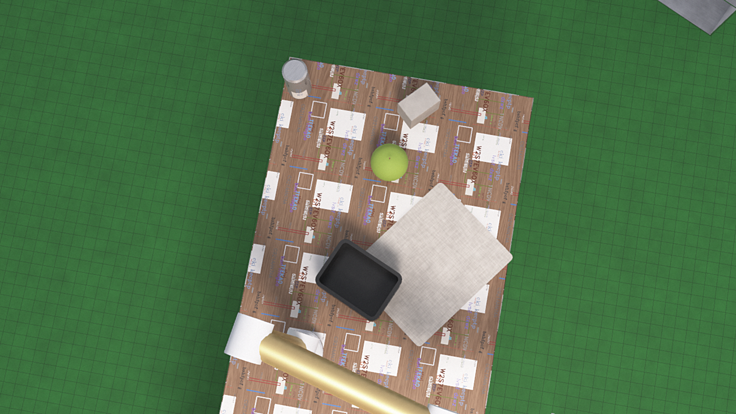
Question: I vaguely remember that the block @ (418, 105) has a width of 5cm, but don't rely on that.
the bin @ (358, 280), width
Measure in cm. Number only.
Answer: 16

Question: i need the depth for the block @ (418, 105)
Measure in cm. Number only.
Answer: 198

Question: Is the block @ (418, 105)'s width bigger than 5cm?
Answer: Yes

